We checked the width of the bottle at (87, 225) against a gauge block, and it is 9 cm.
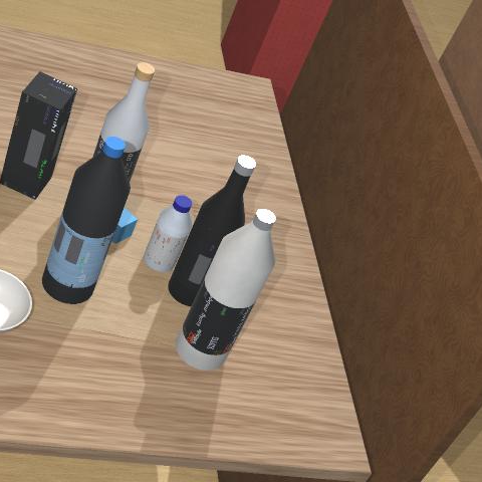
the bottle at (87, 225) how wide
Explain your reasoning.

Real size ≈ 9.0 cm (given)
Answer: 9.0 cm
